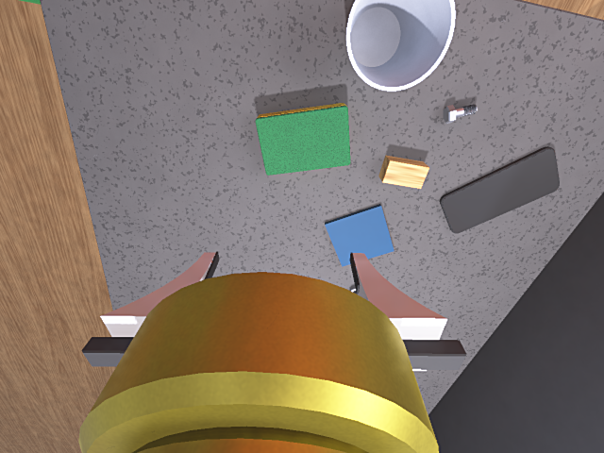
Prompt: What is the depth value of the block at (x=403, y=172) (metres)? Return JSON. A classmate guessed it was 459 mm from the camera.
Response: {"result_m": 0.378}

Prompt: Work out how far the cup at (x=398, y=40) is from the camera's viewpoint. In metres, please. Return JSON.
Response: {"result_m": 0.319}

